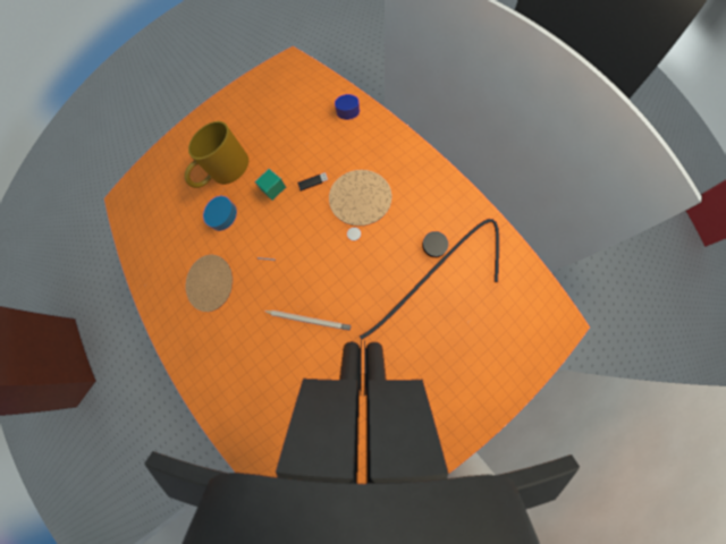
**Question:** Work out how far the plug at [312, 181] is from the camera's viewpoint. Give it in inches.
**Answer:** 17

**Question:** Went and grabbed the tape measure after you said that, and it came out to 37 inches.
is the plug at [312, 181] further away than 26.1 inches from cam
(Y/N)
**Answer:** Y

